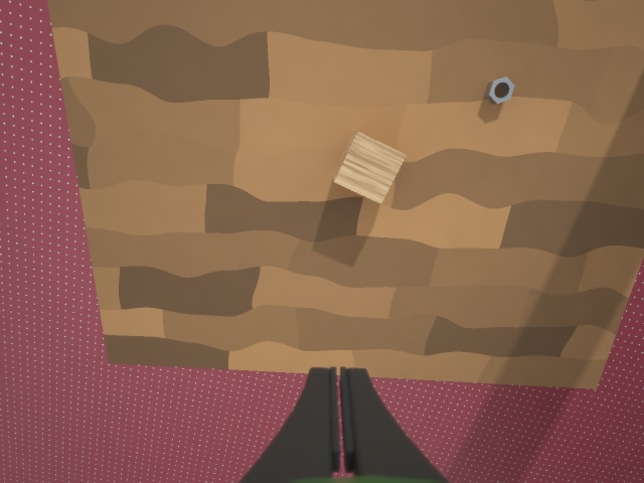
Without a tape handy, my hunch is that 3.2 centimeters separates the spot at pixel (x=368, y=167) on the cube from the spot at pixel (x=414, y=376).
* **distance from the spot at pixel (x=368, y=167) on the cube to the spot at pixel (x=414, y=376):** 25.8 centimeters.
